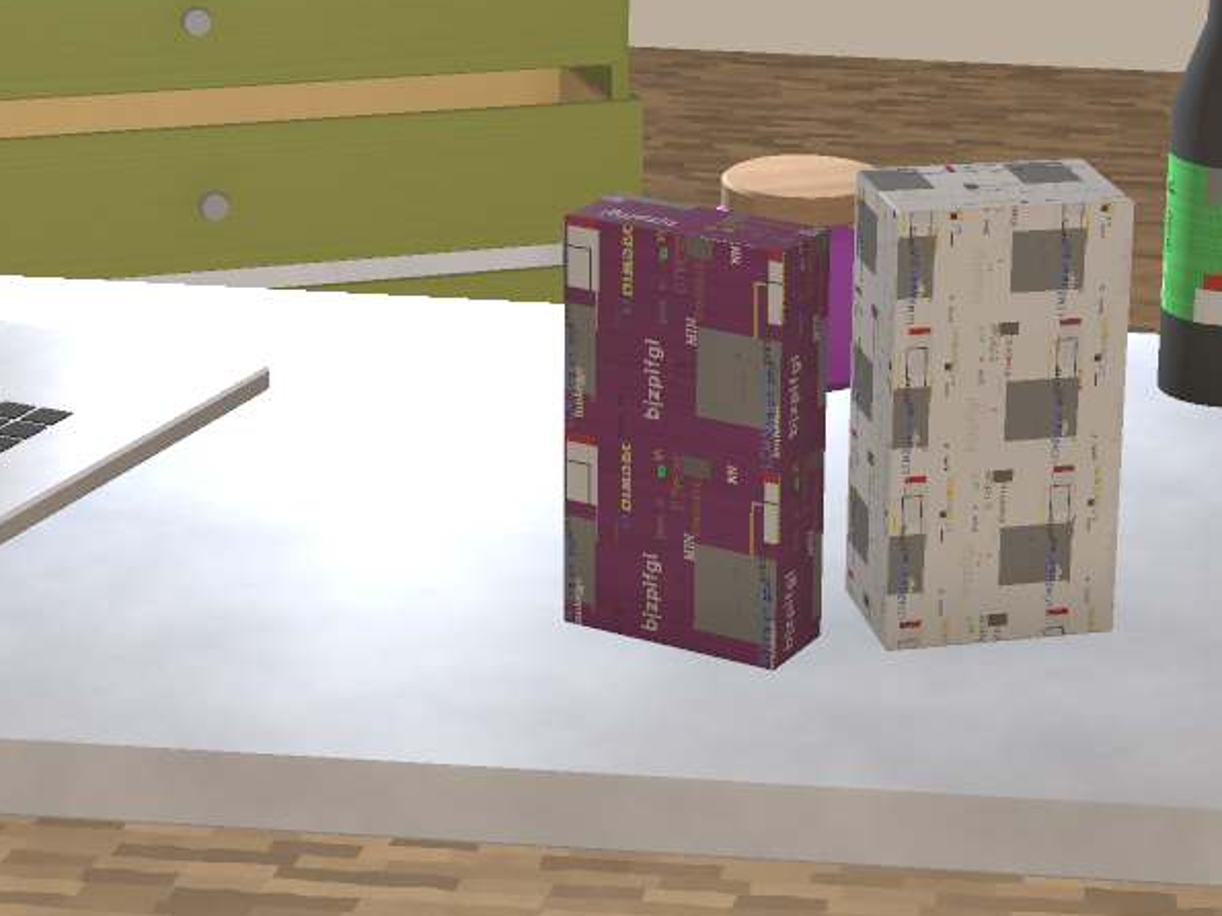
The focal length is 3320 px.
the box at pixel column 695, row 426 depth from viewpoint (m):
1.24
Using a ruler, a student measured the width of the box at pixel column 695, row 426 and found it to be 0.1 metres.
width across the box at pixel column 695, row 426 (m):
0.1
